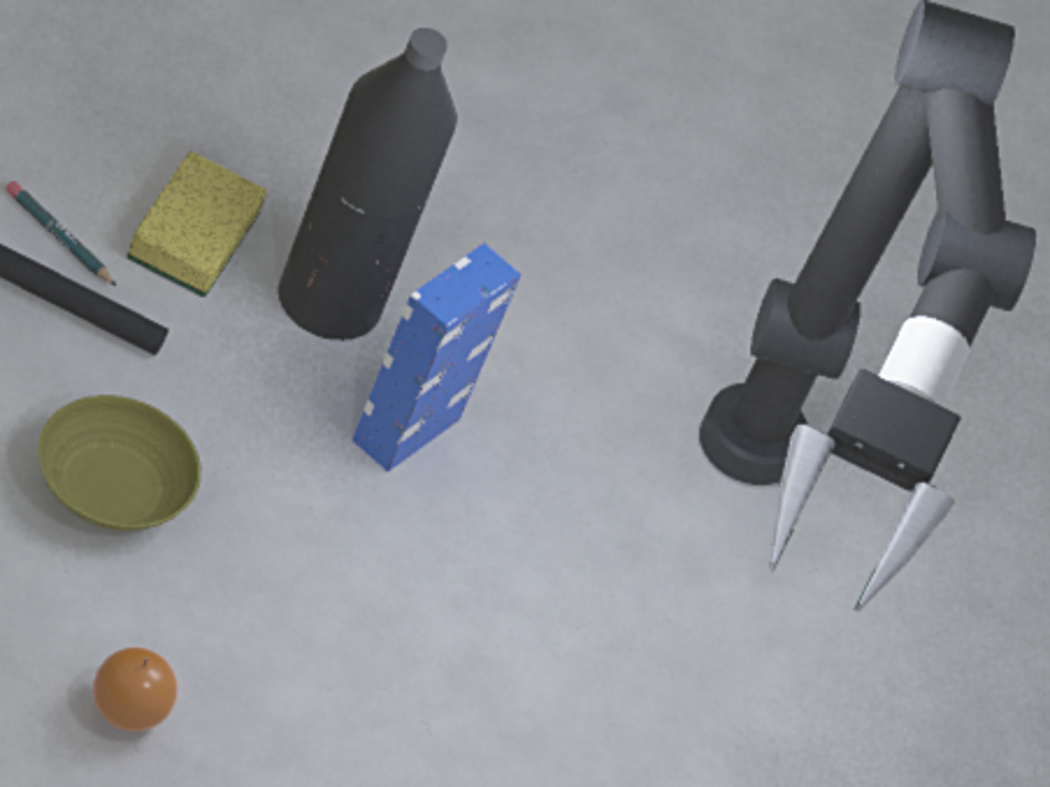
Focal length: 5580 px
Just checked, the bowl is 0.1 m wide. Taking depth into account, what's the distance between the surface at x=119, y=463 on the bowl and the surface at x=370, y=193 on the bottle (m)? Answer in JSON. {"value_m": 0.23}
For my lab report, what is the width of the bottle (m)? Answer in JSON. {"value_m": 0.07}
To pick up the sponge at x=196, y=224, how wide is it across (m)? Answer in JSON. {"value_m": 0.06}
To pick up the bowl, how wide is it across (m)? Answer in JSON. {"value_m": 0.1}
